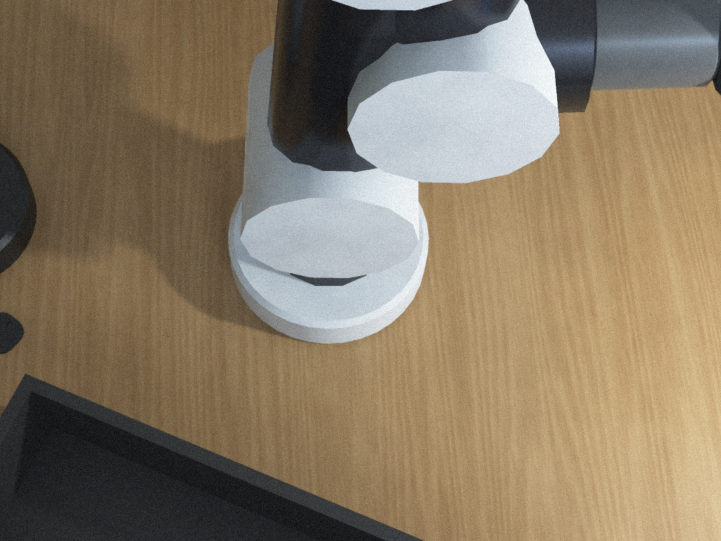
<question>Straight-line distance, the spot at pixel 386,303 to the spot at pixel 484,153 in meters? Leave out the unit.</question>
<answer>0.216</answer>
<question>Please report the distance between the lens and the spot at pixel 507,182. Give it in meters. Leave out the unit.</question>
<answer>0.922</answer>
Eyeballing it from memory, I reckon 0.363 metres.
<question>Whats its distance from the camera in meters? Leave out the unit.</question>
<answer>0.922</answer>
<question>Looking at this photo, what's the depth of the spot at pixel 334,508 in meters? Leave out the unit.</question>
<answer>0.733</answer>
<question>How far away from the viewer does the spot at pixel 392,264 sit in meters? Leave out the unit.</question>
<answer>0.769</answer>
